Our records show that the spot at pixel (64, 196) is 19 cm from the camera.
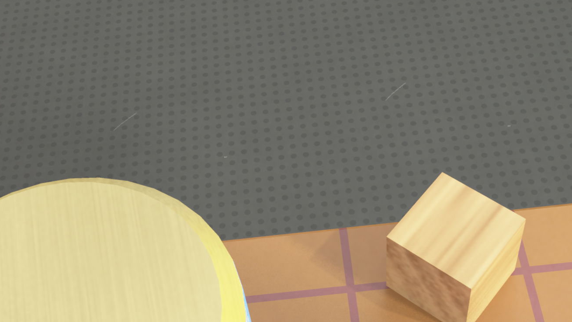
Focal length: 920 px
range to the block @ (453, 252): 26.7 cm
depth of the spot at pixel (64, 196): 19 cm
